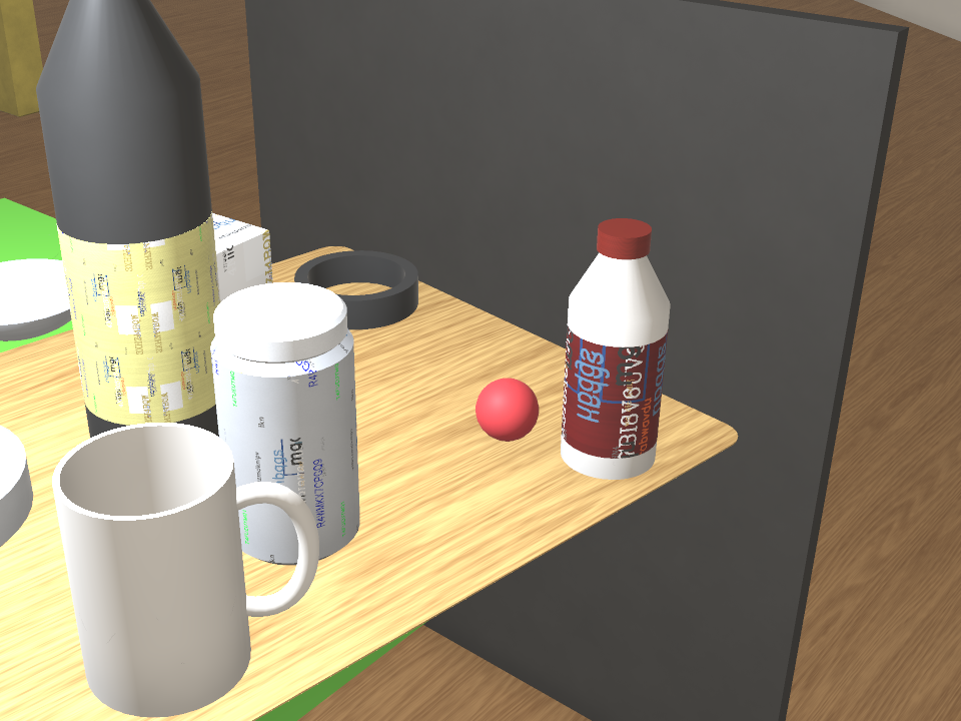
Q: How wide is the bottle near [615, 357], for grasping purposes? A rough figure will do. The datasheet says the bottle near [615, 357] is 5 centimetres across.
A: 5 centimetres
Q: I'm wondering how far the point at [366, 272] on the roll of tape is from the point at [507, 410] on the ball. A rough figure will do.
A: 25 centimetres
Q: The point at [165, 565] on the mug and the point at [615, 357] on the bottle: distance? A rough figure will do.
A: 26 centimetres
